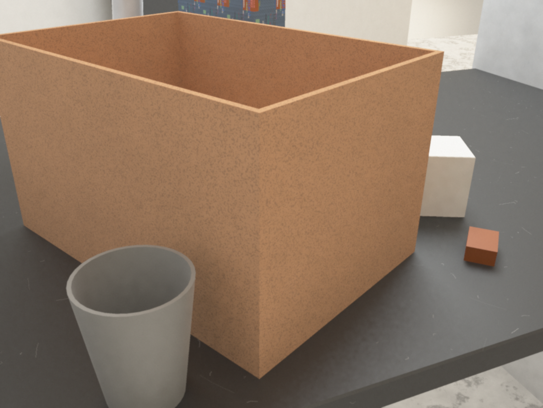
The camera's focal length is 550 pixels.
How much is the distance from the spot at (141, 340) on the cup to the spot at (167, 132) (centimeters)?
~15.2 centimetres

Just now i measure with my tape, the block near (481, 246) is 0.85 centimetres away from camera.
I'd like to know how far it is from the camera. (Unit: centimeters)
That 0.85 centimetres doesn't fit this picture. I'd estimate 59.6 centimetres.

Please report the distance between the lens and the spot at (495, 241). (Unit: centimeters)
~60.6 centimetres

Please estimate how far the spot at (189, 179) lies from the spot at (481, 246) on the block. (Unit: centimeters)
~34.6 centimetres

